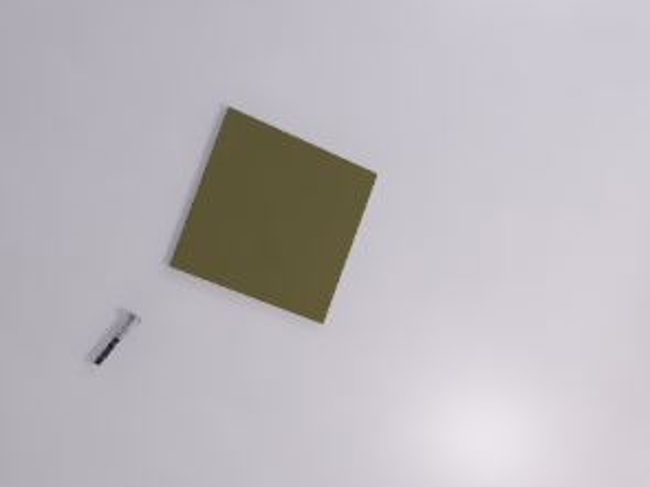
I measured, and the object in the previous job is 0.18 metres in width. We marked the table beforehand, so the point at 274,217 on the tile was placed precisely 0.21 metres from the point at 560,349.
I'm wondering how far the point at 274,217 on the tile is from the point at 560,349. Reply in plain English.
Using the given value, 0.21 metres.

